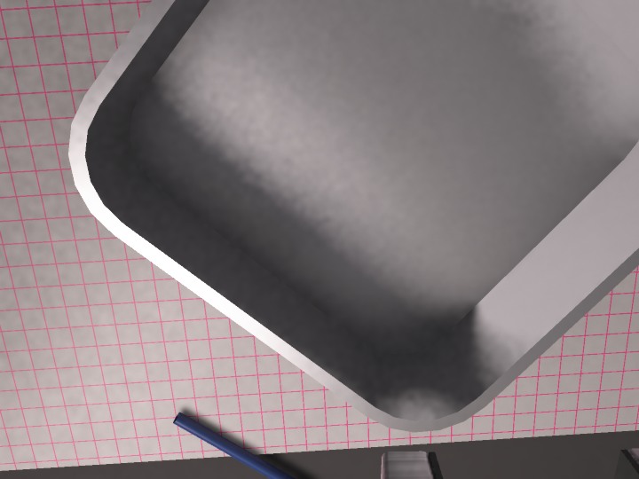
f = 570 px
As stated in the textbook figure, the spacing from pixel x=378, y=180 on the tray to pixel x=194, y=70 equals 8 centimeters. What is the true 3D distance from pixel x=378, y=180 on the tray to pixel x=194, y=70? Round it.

8 centimeters

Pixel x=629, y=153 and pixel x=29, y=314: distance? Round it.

25 centimeters

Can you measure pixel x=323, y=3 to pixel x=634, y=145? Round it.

13 centimeters

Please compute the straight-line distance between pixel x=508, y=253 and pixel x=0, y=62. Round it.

21 centimeters

